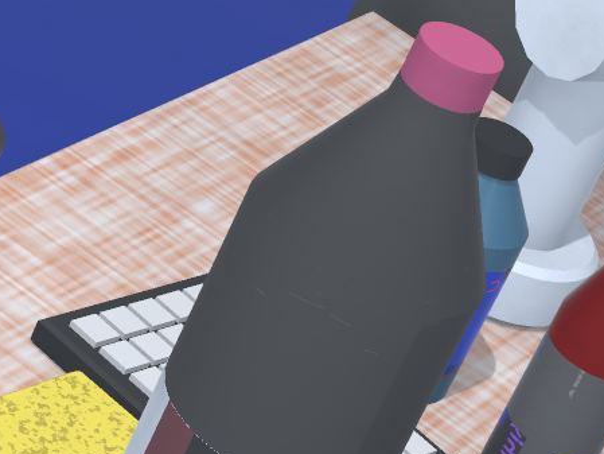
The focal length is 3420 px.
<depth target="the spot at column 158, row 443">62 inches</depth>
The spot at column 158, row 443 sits 62 inches from the camera.
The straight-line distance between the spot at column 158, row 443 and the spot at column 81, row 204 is 21.7 inches.
